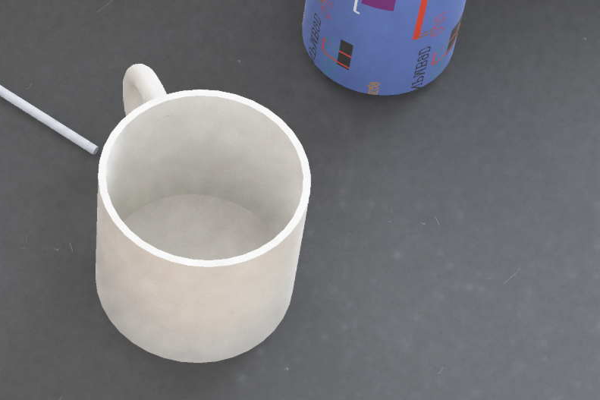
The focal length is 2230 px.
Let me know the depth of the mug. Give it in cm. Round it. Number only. 98
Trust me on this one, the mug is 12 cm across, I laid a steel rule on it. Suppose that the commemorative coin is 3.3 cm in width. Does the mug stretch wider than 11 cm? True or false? True
